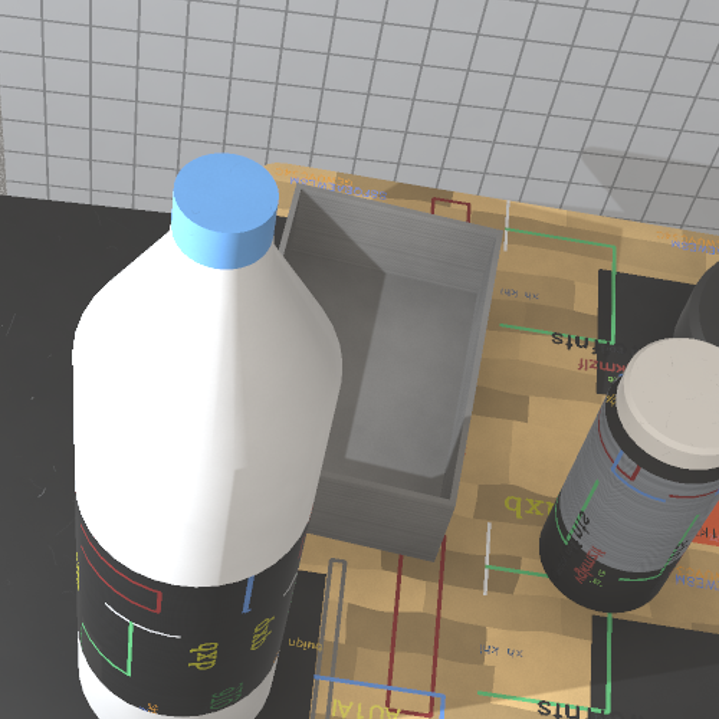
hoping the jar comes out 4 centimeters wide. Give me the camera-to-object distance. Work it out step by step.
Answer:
Actual span ≈ 6.1 cm
Edge pixels: (584, 443), (712, 507)
Apparent span = √((712 - 584)² + (507 - 443)²) = 143 px
Focal length ≈ 1590 px
Depth = focal length × actual span / apparent span = 1590 × 6.1 / 143 = 67.8 cm
